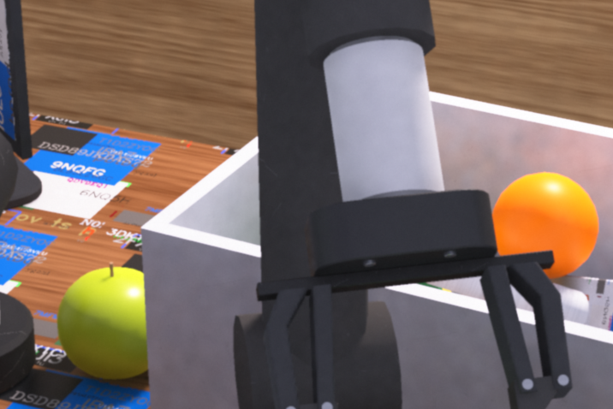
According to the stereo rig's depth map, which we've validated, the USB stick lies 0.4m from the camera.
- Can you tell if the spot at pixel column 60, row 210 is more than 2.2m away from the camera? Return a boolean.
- false
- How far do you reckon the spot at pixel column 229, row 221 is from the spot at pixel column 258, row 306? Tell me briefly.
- Just about 0.1m.
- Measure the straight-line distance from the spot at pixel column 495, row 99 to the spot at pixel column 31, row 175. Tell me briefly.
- roughly 0.5m
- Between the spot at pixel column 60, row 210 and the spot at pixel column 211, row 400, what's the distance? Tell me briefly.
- ~0.4m
